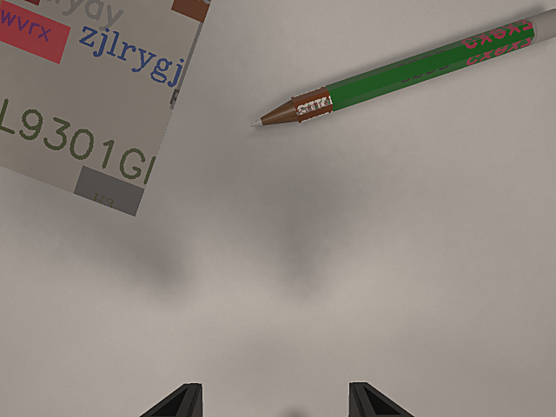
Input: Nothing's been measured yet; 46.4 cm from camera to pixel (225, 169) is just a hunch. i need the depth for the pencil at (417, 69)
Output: 13.5 cm
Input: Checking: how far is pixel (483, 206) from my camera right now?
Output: 15 cm
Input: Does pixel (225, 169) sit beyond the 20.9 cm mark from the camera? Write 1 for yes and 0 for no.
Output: 0
